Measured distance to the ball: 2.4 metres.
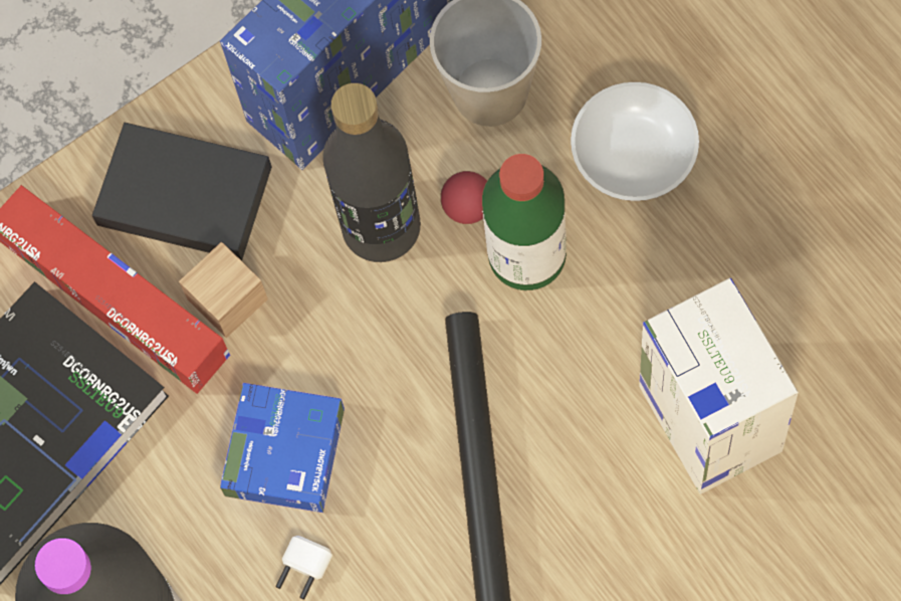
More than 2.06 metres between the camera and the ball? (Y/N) Y.
